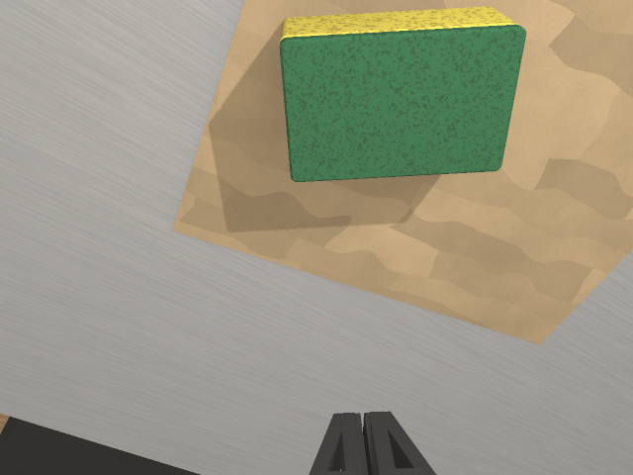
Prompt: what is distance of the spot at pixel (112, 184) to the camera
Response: 26.6 cm

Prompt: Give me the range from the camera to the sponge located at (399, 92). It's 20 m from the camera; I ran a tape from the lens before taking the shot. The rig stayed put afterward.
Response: About 19.9 cm, going by the photo. Is 20 m a typo?

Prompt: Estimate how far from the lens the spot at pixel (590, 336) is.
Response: 34.5 cm

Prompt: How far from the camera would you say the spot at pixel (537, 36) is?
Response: 22.8 cm

